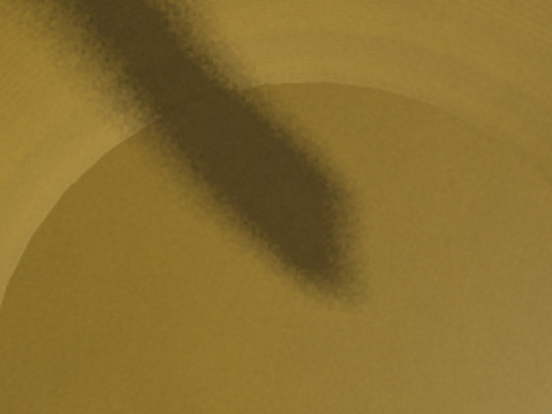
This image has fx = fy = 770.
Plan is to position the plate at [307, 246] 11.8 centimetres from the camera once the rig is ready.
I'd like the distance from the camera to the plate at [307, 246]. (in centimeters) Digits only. 14.3
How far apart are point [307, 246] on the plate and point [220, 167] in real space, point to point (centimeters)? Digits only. 2.2
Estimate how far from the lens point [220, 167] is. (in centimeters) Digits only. 14.1
